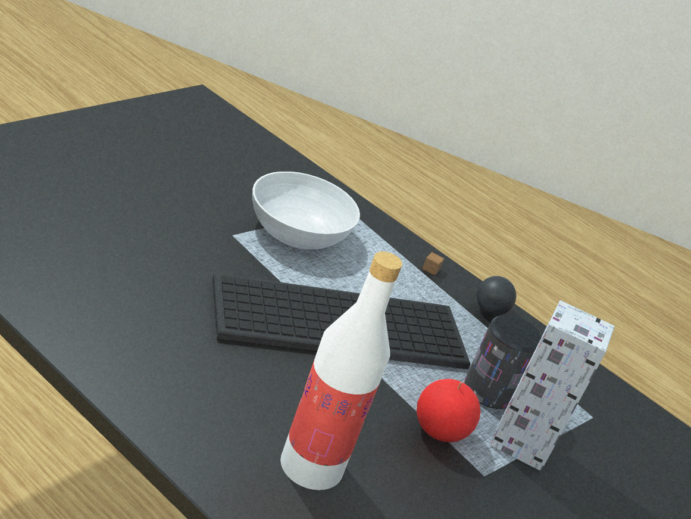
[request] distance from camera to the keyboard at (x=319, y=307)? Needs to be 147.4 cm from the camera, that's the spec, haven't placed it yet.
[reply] 144.6 cm
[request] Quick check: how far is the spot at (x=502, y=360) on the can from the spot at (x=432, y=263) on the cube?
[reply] 30.6 cm
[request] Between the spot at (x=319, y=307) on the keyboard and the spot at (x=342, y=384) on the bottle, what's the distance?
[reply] 35.5 cm
